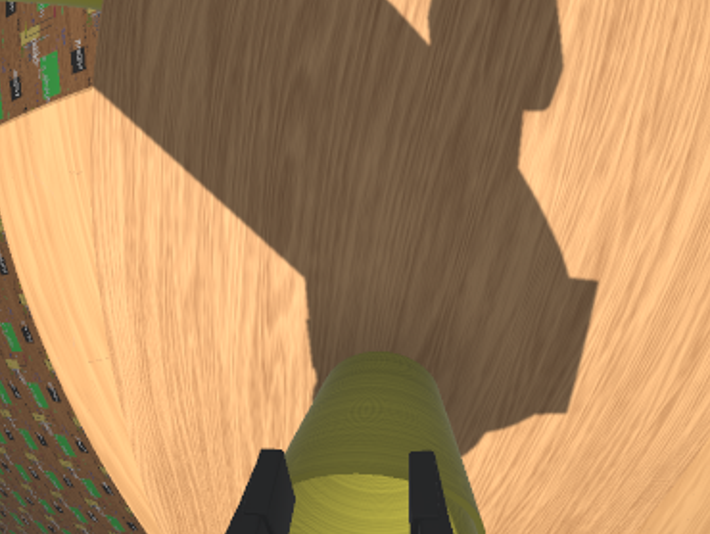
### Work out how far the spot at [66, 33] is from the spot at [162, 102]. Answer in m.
1.234 metres.

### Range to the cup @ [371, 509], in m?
0.193 metres.

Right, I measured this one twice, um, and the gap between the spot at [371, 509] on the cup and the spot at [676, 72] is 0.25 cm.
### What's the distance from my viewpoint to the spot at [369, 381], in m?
0.18 metres.

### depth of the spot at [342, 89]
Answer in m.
0.168 metres.

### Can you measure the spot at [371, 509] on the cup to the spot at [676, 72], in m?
That 0.25 cm doesn't fit this picture. I'd estimate 0.248 metres.

